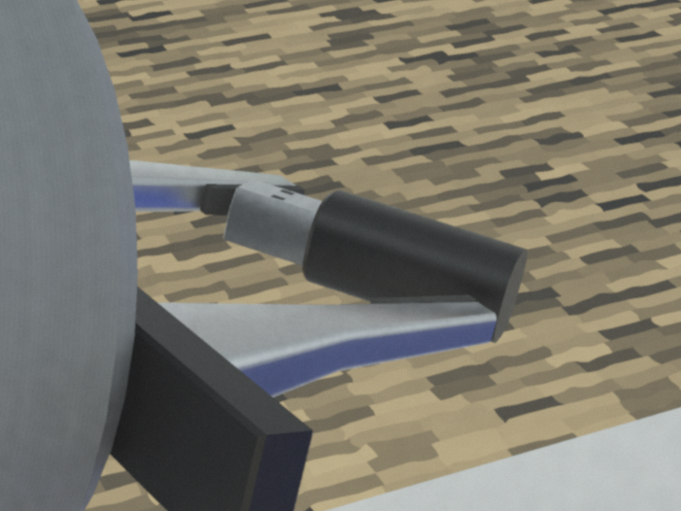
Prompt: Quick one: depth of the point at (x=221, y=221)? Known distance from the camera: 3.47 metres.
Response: 3.47 metres

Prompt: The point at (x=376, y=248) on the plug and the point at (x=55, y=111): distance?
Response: 0.1 metres

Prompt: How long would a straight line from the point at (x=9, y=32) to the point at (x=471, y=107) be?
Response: 3.76 metres

